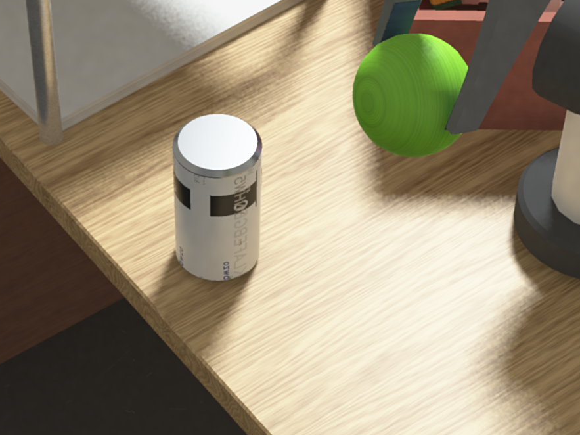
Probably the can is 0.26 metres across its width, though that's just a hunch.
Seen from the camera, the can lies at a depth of 1.24 metres.
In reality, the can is 0.06 metres wide.
